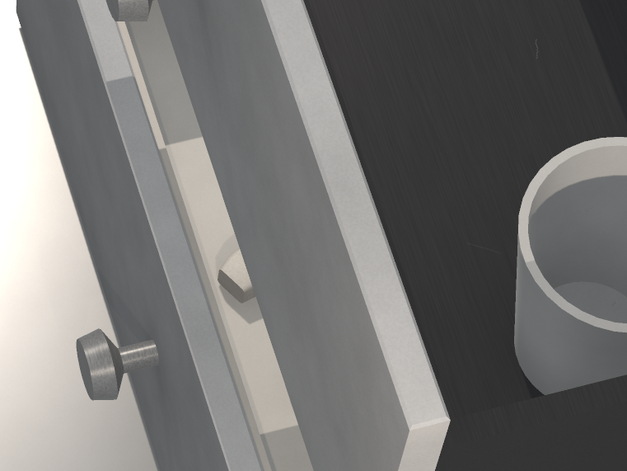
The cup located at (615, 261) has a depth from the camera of 123.4 cm.
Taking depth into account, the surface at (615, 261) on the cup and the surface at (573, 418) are 13.4 cm apart.
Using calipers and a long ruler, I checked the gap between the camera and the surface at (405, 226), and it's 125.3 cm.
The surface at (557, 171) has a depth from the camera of 118 cm.
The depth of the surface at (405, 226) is 125.3 cm.
